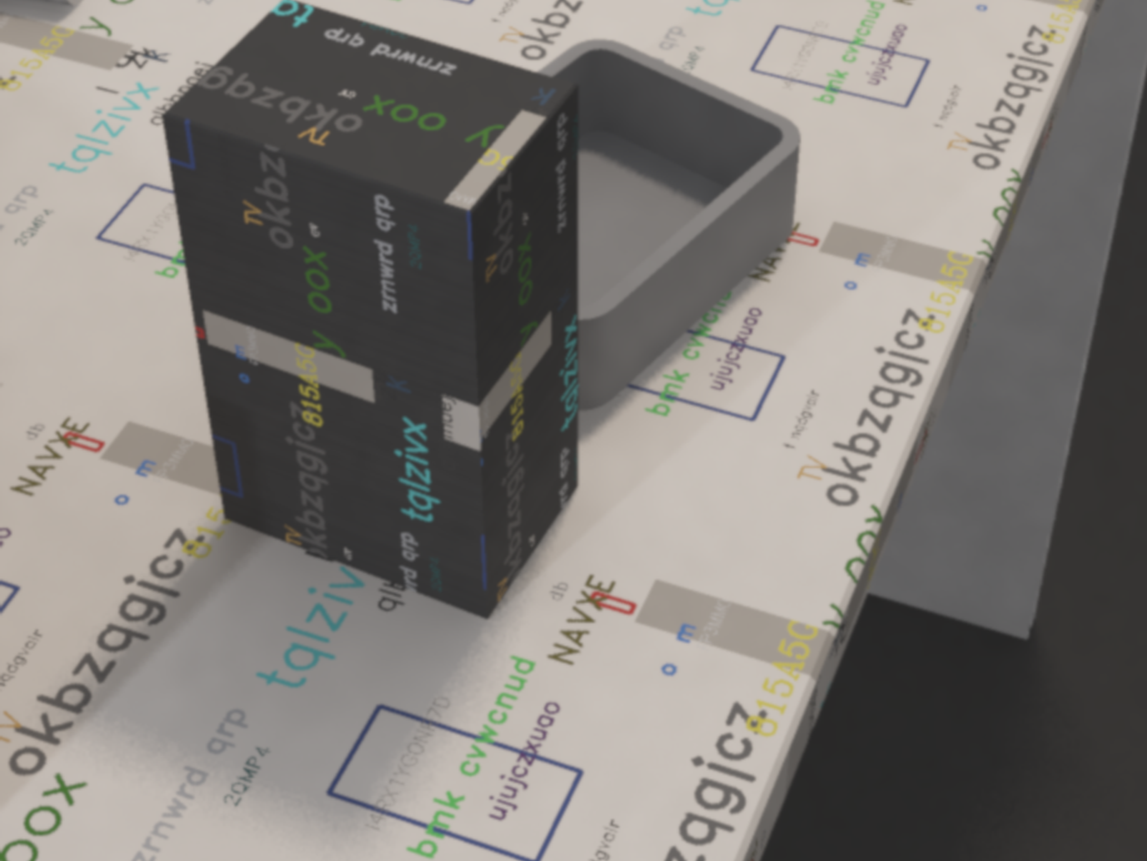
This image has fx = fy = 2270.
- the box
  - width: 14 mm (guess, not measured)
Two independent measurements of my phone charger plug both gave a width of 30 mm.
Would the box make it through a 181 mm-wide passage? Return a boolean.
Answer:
true
